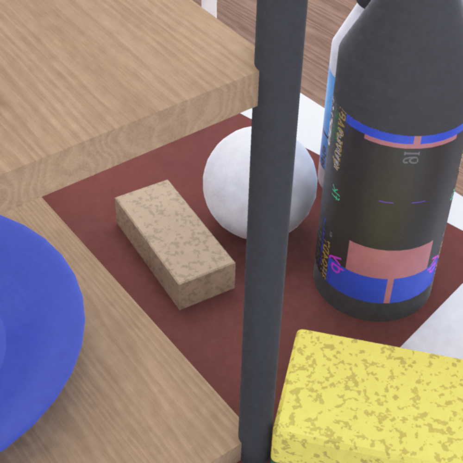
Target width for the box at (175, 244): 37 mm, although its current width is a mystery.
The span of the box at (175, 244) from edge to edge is 40 mm.
